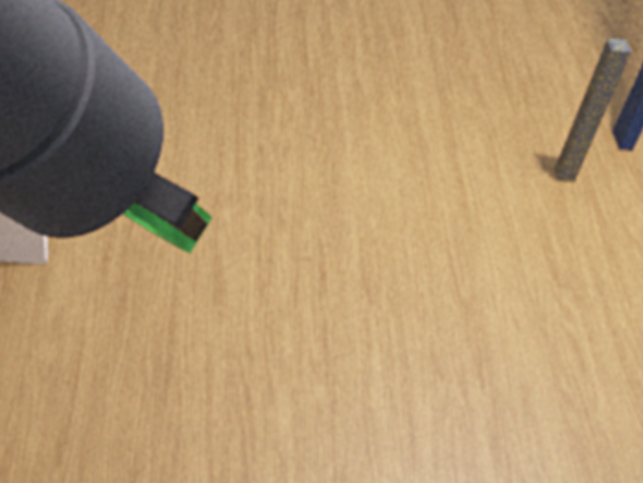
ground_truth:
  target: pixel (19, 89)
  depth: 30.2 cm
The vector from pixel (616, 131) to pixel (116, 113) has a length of 189.3 cm.
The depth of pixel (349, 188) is 187.5 cm.
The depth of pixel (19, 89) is 30.2 cm.
